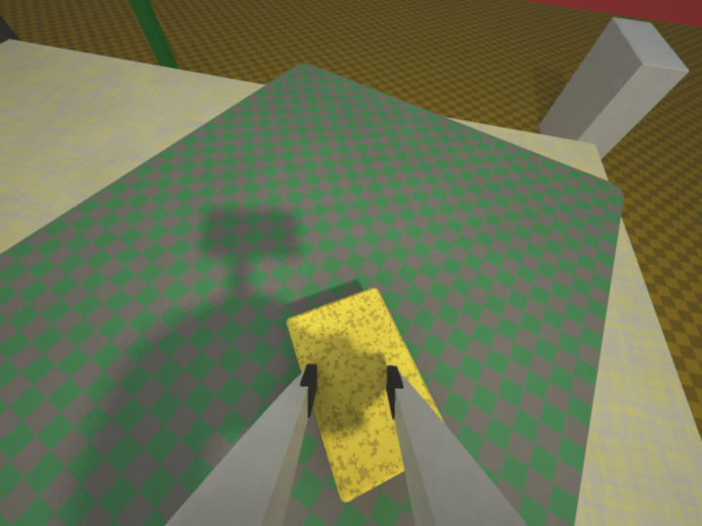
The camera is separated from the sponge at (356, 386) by 15 centimetres.
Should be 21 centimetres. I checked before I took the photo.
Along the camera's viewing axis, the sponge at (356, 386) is 21 centimetres out.
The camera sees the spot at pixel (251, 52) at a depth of 313 centimetres.
